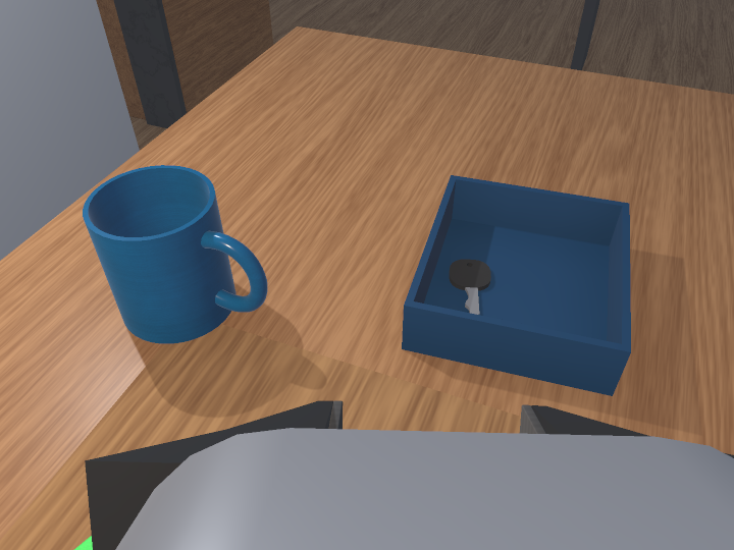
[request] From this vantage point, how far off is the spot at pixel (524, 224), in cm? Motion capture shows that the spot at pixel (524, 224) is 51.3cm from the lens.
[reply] It's 51.3cm away.
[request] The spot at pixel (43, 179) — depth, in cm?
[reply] The camera is 96.5cm from the spot at pixel (43, 179).
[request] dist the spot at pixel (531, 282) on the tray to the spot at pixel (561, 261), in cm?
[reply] I get 3.7cm.
